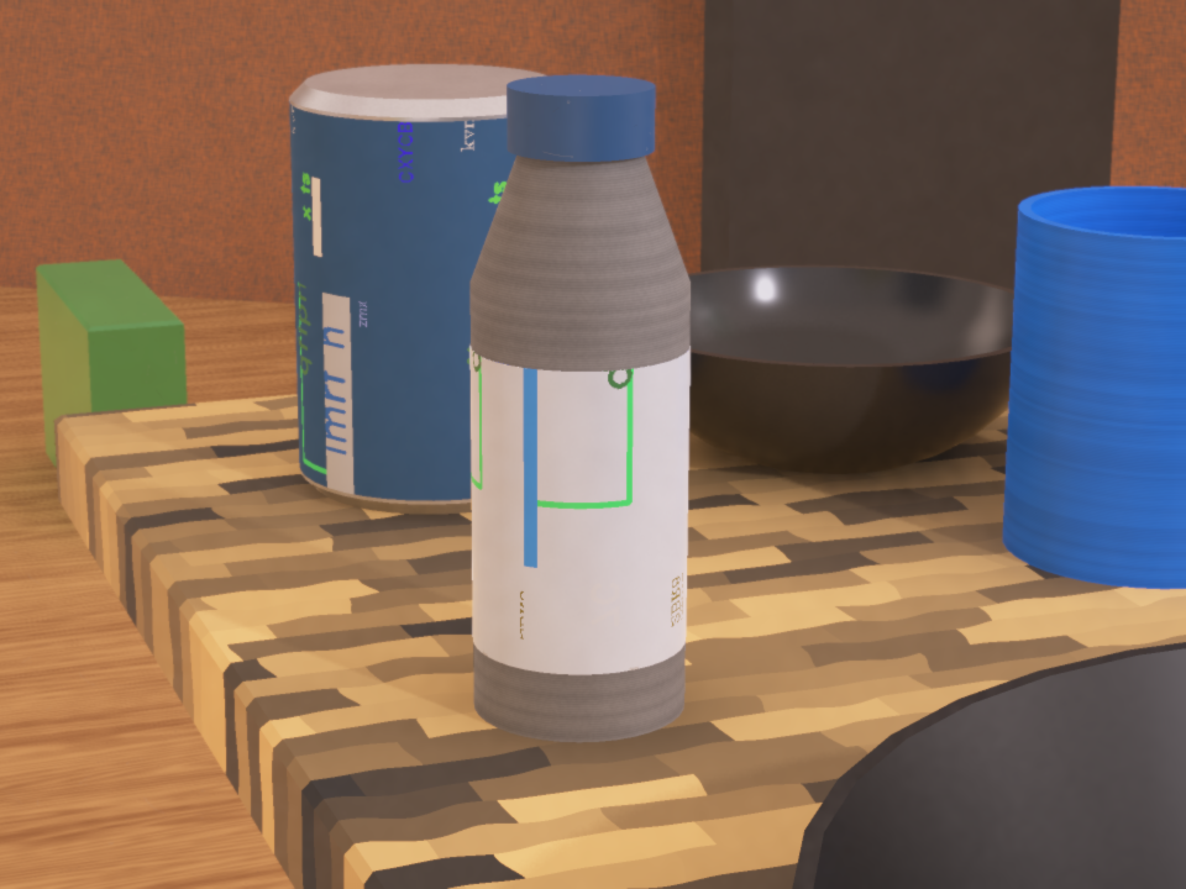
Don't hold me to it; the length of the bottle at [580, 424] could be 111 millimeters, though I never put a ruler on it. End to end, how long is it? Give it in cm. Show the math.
Distance ~ 54.2 cm
Endpoints: (580, 75), (580, 741)
Size in pixels = 741 - 75 = 666 px
Focal length ~ 2650 px
Actual size = distance * size in pixels / focal length = 54.2 * 666 / 2650 = 13.6 cm
